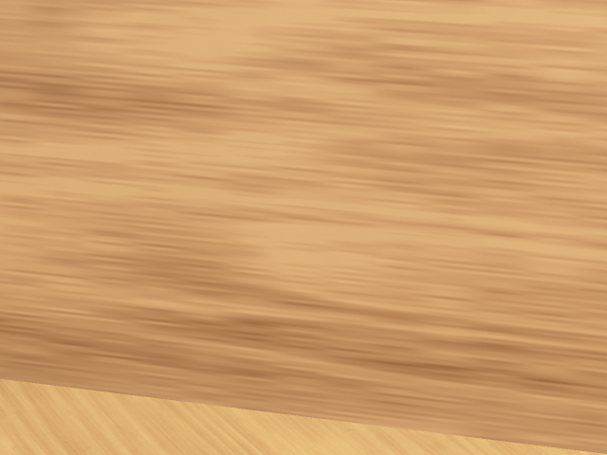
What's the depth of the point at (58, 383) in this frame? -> The point at (58, 383) has a depth from the camera of 0.669 meters.
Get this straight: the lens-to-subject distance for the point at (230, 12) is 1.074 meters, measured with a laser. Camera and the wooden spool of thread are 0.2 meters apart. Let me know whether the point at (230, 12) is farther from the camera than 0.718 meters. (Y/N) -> Y
